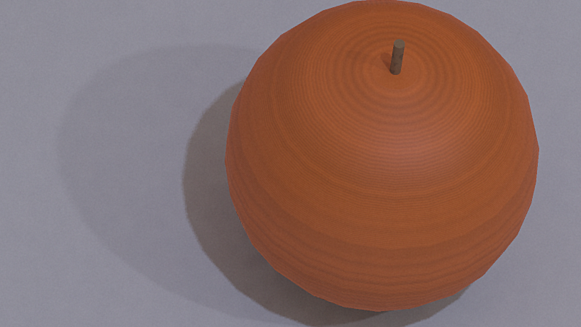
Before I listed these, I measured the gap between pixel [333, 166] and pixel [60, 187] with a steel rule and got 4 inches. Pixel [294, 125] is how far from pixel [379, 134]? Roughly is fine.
1 inch.
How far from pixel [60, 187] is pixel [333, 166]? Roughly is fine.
4 inches.
